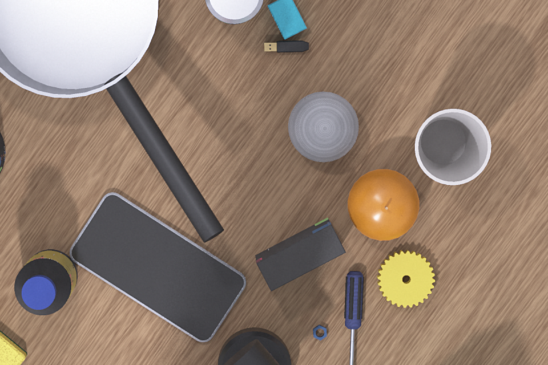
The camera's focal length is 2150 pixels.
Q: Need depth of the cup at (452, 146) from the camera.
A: I'd say 6.8 feet.
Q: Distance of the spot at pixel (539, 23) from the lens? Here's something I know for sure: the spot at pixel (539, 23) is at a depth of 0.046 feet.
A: That 0.046 feet doesn't fit this picture. I'd estimate 6.8 feet.
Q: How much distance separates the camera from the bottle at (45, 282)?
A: The depth is 6.3 feet.
